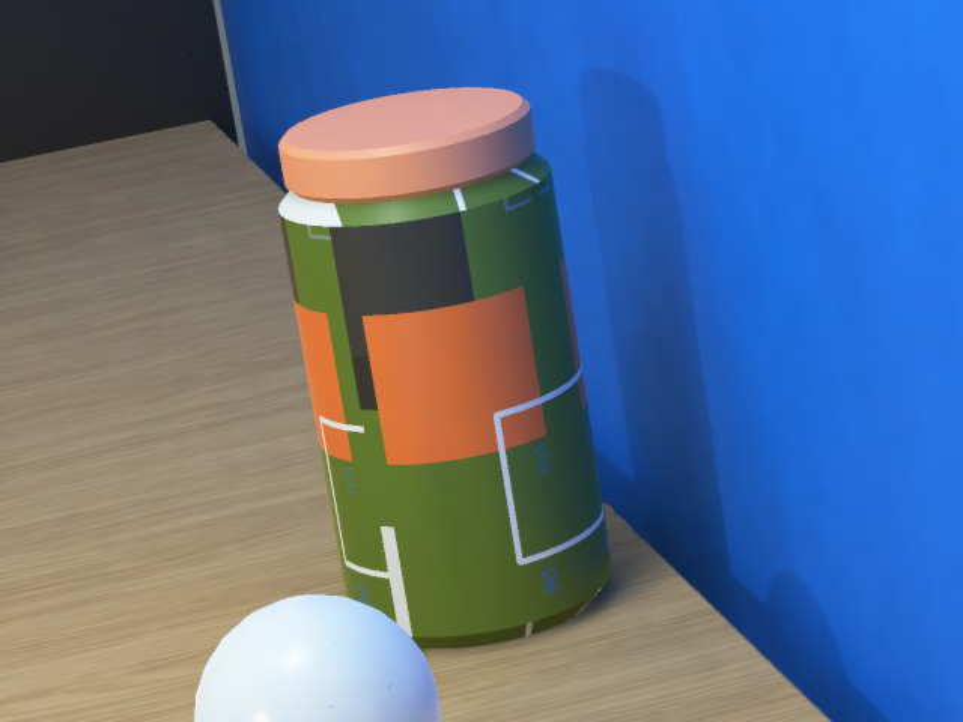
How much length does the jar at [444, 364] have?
around 6 inches
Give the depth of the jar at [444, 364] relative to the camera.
around 40 inches
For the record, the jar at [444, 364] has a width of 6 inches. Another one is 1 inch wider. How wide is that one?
7 inches
